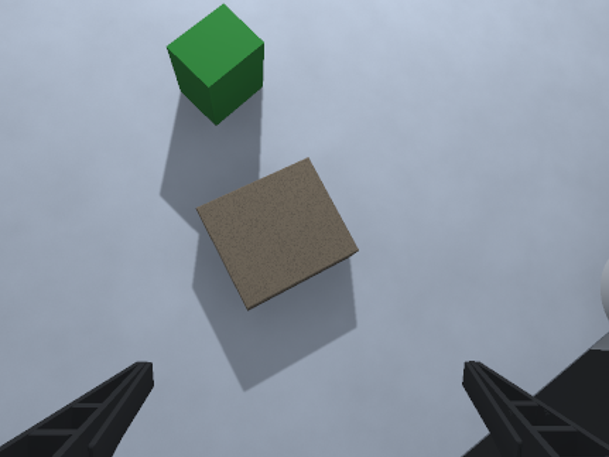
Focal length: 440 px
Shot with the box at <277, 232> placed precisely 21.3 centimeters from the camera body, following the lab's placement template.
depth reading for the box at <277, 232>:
21.3 centimeters
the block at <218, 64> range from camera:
20.9 centimeters
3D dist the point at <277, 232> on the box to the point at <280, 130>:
6.7 centimeters
